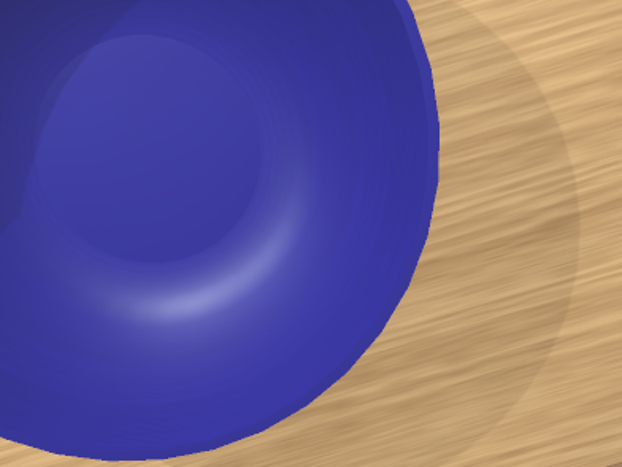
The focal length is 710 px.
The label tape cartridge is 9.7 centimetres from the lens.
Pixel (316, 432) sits 24.7 centimetres from the camera.
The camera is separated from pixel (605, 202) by 23.8 centimetres.
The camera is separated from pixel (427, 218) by 18.9 centimetres.
